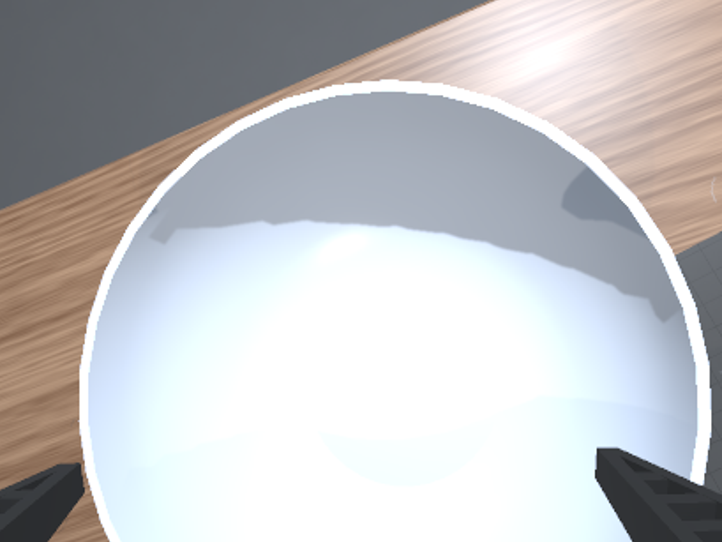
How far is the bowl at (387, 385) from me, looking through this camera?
9.1 in, roughly.
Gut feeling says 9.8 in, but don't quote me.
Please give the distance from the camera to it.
Roughly 9.1 in.
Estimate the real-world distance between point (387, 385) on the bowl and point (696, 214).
My estimate is 4.7 in.
